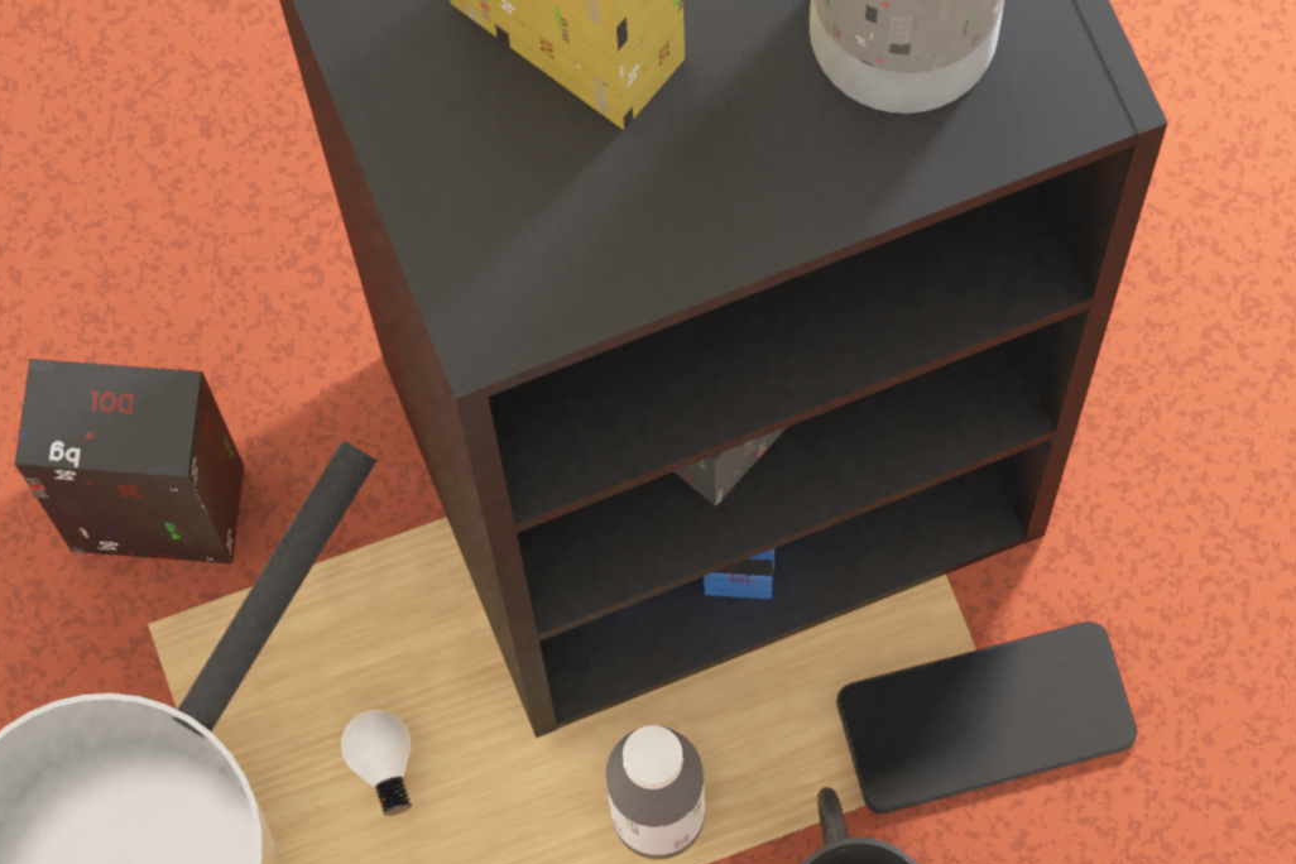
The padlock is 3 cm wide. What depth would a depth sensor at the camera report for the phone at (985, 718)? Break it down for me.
True size ~ 7.4 cm
Edges: (969, 652), (1003, 782)
Apparent size = sqrt((1003 - 969)**2 + (782 - 652)**2) = 134 px
Focal length ~ 3610 px
Distance from the camera = focal length * true size / apparent size = 3610 * 7.4 / 134 = 199.4 cm
